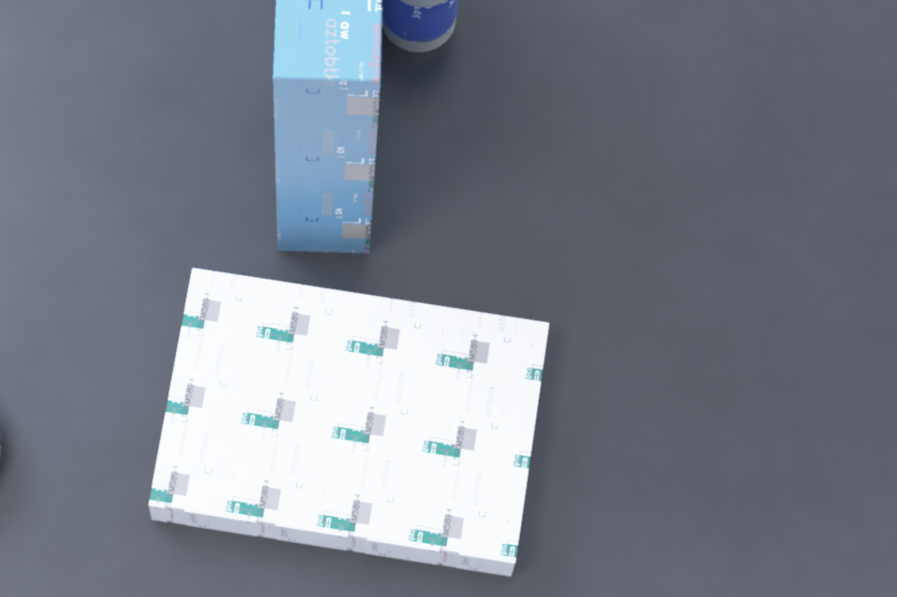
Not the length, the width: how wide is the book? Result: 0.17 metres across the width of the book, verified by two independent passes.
0.17 metres
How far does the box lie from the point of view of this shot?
1.71 metres
